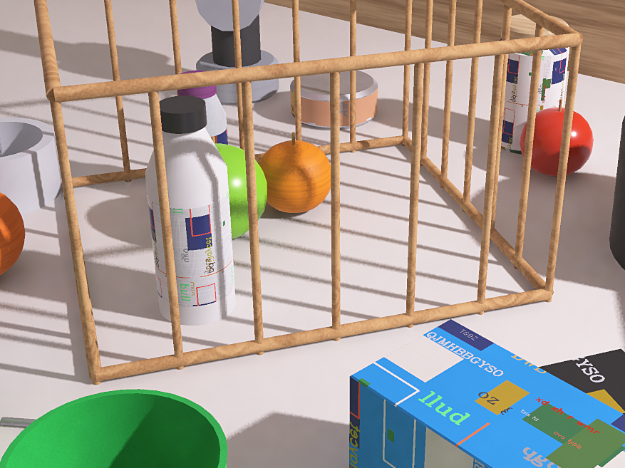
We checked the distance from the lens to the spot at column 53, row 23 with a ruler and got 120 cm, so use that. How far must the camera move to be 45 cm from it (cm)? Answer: 75
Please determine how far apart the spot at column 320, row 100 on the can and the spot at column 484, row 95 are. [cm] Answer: 18.7
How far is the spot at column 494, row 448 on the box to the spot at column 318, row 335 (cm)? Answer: 21
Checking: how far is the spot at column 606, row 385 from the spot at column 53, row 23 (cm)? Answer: 89.3
